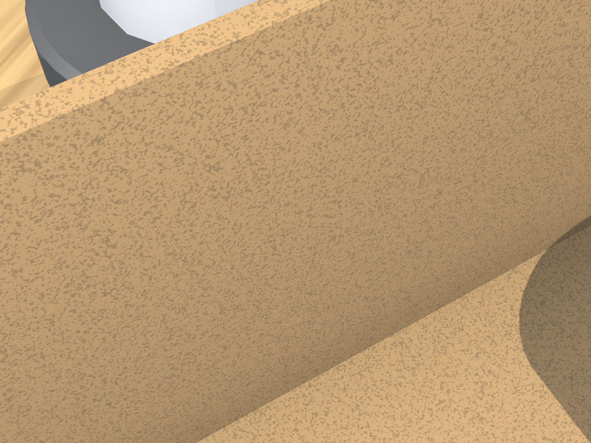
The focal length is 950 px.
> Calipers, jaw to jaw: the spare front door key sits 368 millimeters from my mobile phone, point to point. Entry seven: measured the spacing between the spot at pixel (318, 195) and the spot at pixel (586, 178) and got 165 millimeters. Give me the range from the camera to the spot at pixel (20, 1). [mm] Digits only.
573
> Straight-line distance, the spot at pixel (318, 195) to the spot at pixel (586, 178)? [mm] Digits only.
165
